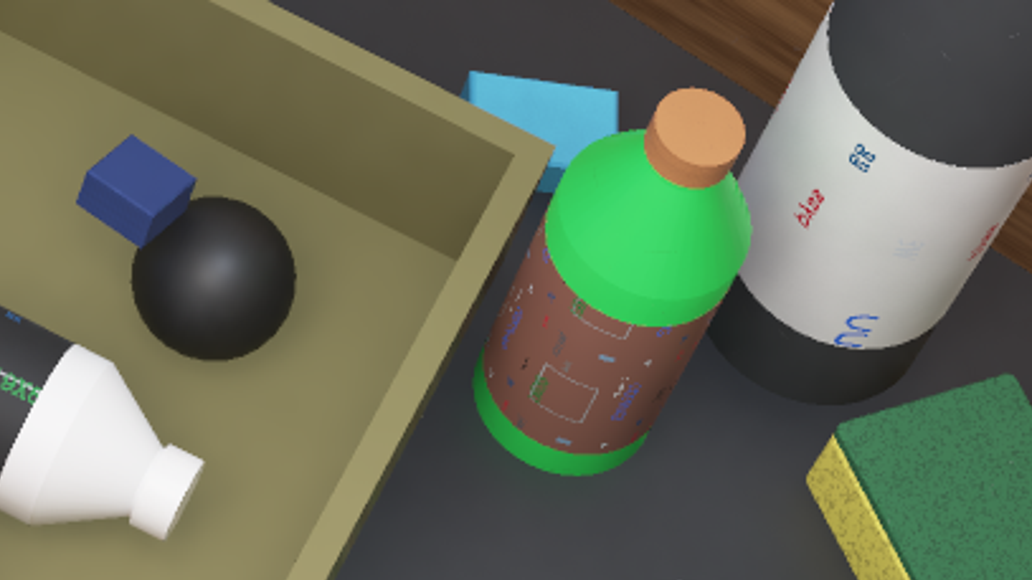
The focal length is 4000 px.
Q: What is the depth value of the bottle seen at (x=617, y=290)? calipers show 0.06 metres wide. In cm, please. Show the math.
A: True size: about 6.0 cm (from the question)
Edges: (535, 235), (708, 322)
Size in pixels = sqrt((708 - 535)^2 + (322 - 235)^2) = 194 px
Distance from the camera = focal length * true size / size in pixels = 4000 * 6.0 / 194 = 123.7 cm
